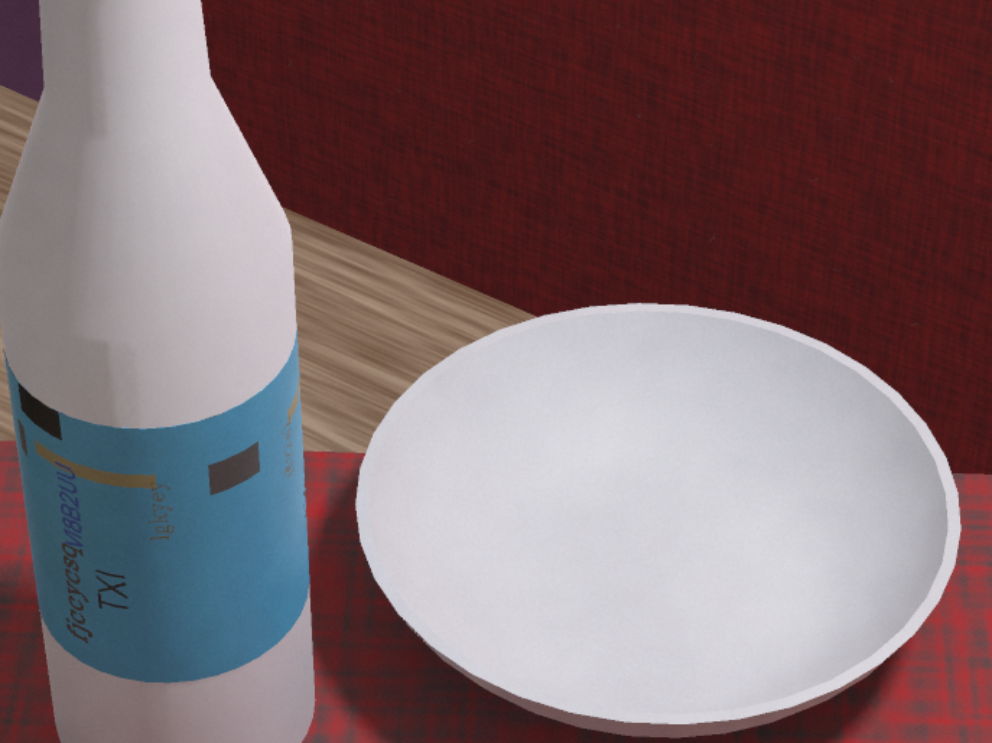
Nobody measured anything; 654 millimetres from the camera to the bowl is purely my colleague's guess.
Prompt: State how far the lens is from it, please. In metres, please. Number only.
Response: 0.759

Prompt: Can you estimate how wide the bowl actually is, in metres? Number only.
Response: 0.141

